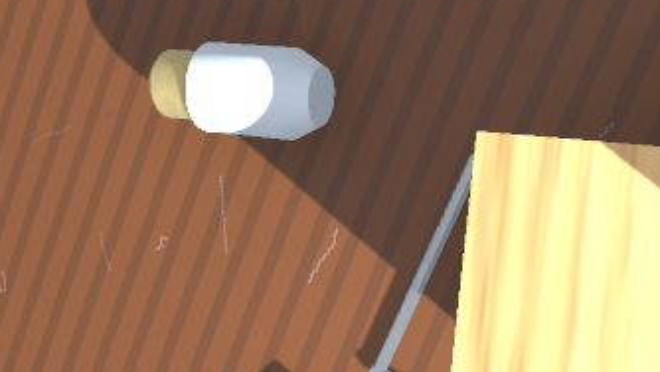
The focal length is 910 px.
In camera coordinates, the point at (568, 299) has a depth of 14.9 centimeters.
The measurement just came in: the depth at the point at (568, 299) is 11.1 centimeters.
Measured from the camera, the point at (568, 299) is 11.1 centimeters away.
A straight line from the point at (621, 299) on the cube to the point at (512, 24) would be 6.1 centimeters long.
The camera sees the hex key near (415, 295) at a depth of 15.8 centimeters.
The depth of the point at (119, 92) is 18.8 centimeters.
